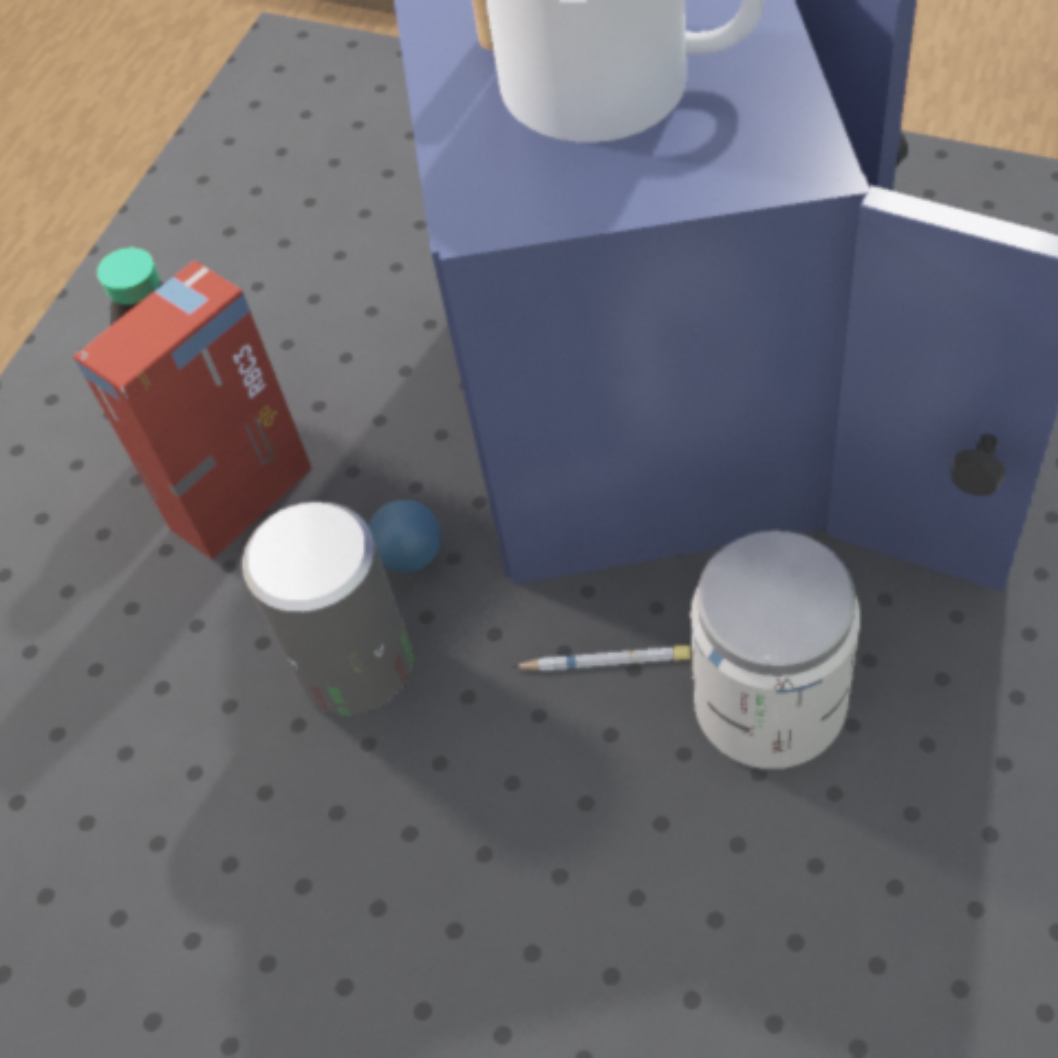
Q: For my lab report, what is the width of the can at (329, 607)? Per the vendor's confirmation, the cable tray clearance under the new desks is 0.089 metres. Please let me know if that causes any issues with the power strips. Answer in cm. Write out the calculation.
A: Depth ≈ 75.6 cm
Endpoints: (275, 636), (386, 581)
Apparent size = √((386 - 275)² + (636 - 581)²) = 124 px
Focal length ≈ 1470 px
True size = depth × apparent size / focal length = 75.6 × 124 / 1470 = 6.4 cm
